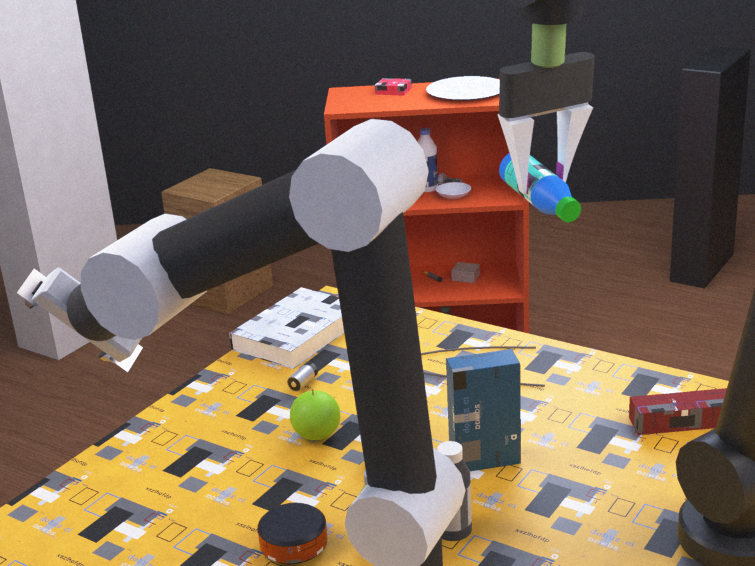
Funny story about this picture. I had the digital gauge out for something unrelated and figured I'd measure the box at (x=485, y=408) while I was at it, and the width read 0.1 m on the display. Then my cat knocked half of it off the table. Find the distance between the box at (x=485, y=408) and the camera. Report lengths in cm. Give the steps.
Actual span = 10.0 cm, as given
Edge pixels: (448, 411), (520, 409)
Span in the image = sqrt((520 - 448)^2 + (411 - 409)^2) = 72 px
Focal length ≈ 1140 px
Depth = focal length * actual span / span in the image = 1140 * 10.0 / 72 = 158.3 cm
